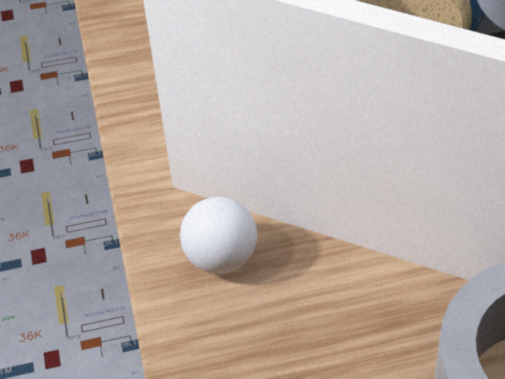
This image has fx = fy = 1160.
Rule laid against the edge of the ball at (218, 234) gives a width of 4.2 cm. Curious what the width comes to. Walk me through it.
Actual size ≈ 4.2 cm, as given
No estimate is needed, so the answer is 4.2 cm.
